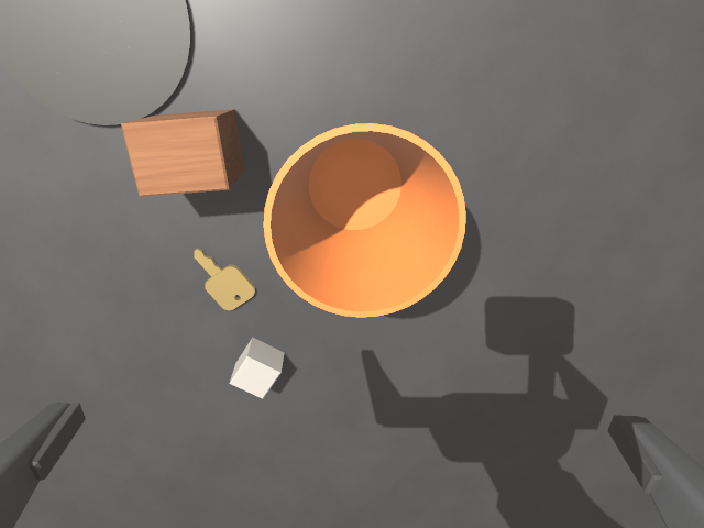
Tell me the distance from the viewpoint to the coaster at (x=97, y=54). 24.1 cm
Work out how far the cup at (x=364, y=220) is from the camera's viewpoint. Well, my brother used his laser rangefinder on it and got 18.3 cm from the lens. 18.3 cm
